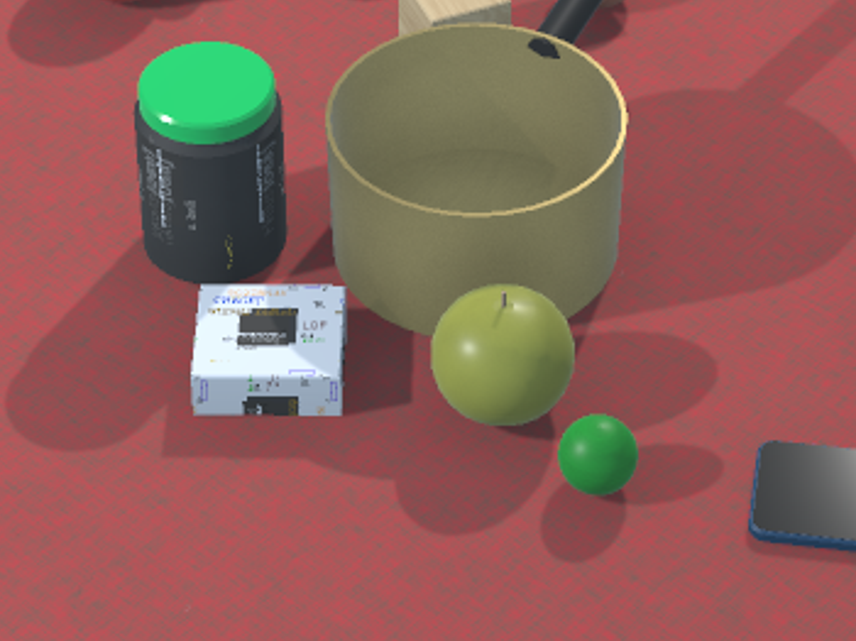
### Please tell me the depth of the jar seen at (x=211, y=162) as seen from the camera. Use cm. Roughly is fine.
194 centimetres

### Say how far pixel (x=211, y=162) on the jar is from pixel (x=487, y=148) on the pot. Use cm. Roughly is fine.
22 centimetres

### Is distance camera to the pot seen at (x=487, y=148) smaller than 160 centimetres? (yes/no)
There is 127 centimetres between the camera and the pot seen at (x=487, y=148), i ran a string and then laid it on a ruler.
yes

